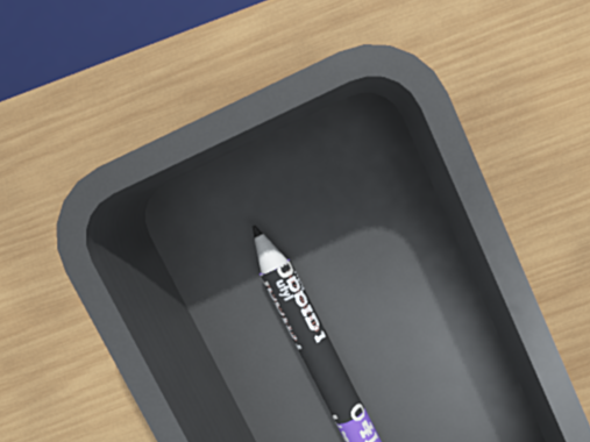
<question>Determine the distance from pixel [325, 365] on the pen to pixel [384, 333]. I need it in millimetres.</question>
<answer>As the crow flies, pixel [325, 365] on the pen to pixel [384, 333] is 23 mm.</answer>
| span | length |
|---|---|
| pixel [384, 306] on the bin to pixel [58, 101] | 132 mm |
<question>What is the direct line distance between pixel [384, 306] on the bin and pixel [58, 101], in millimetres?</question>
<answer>A string stretched from pixel [384, 306] on the bin to pixel [58, 101] would measure 132 mm.</answer>
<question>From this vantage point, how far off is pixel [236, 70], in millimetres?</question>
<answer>Relative to the camera, pixel [236, 70] sits at a depth of 220 mm.</answer>
